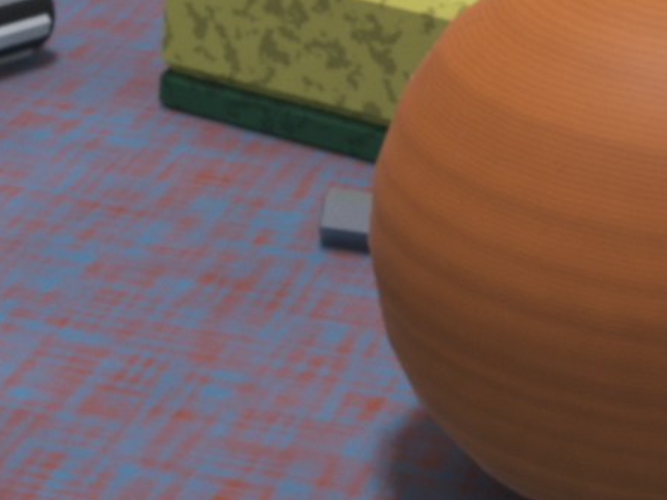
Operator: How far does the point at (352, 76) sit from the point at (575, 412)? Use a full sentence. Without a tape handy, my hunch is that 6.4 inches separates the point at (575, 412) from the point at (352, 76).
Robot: Going straight from the point at (575, 412) to the point at (352, 76) covers 5.6 inches.
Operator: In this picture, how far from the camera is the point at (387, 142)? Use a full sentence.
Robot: In camera coordinates, the point at (387, 142) has a depth of 13.3 inches.
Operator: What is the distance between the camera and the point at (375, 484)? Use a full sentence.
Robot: The camera is separated from the point at (375, 484) by 13.8 inches.
